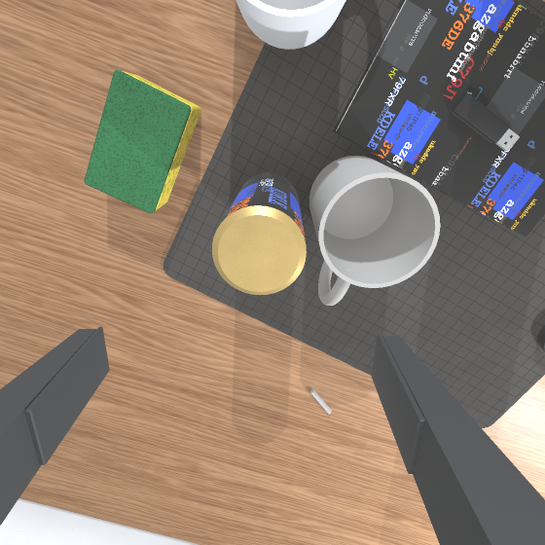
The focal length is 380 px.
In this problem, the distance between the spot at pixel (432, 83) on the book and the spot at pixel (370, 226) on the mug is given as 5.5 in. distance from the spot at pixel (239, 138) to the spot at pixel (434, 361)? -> 13.7 in.
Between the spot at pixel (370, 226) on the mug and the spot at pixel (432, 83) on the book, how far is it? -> 5.5 in.
